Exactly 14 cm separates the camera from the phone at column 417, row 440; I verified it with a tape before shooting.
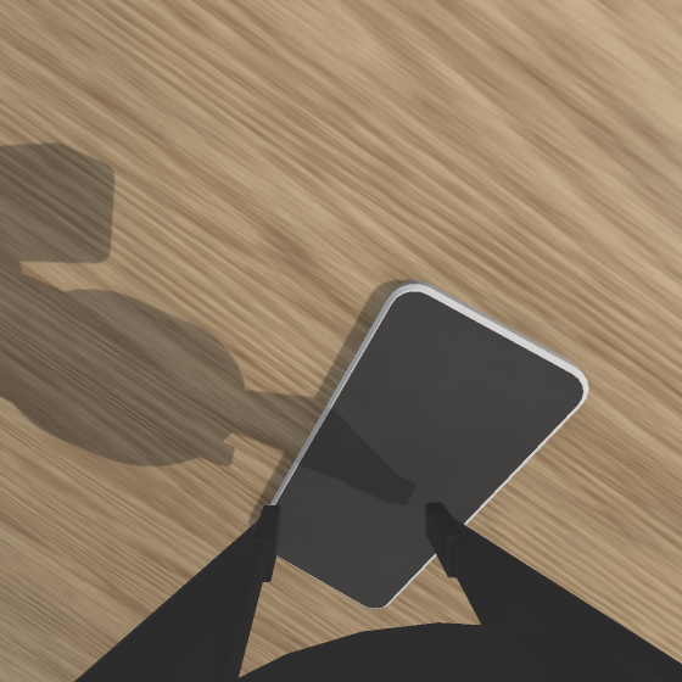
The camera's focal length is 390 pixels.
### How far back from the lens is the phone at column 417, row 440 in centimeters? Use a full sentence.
The depth of the phone at column 417, row 440 is 14 cm.

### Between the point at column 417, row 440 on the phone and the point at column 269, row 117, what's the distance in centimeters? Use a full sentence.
The Euclidean distance from the point at column 417, row 440 on the phone to the point at column 269, row 117 measures 11.8 cm.

